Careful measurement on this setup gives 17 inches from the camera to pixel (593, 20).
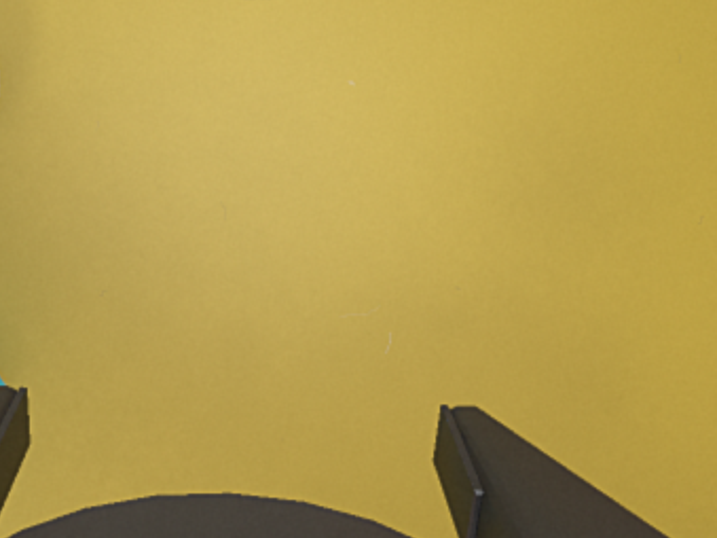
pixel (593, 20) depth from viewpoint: 17 inches
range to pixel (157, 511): 3 inches
